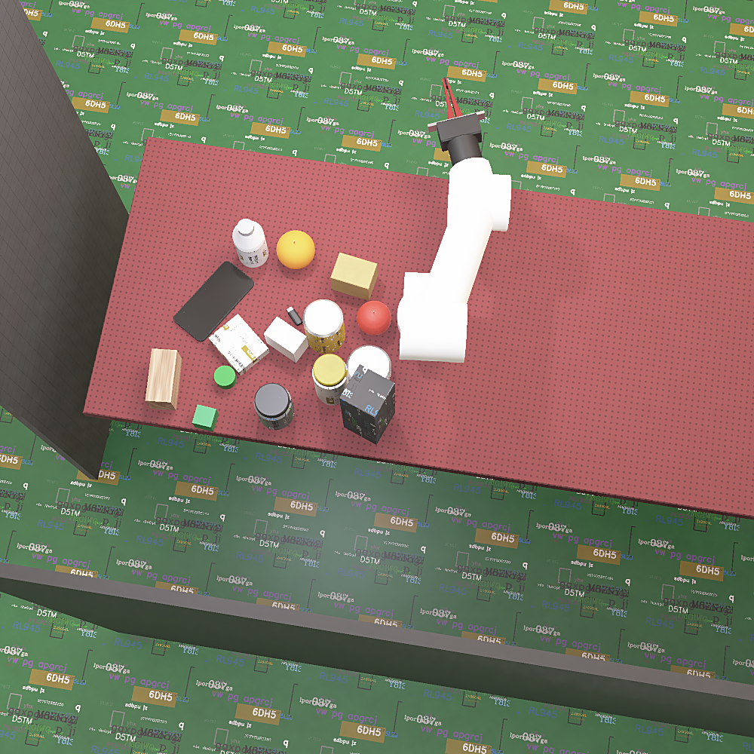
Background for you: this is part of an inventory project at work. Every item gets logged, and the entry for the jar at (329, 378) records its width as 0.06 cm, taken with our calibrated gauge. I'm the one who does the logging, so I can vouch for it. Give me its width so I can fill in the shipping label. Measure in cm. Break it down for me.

0.06 cm can't be right, so I'll go by the picture.
Distance from the camera ≈ 216.4 cm
Edge pixels: (314, 382), (348, 376)
Size in the image = √((348 - 314)² + (382 - 376)²) = 35 px
Focal length ≈ 1220 px
Real size = distance from the camera × size in the image / focal length = 216.4 × 35 / 1220 = 6.2 cm
